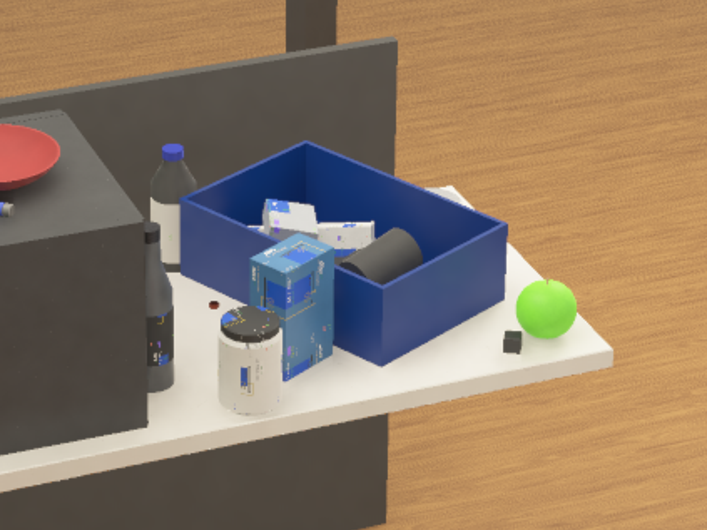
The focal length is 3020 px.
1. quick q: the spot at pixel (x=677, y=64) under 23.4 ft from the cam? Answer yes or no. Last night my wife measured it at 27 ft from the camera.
No.
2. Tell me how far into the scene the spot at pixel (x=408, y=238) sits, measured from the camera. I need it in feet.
16.6
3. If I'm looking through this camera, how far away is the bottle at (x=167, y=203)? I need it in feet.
16.9
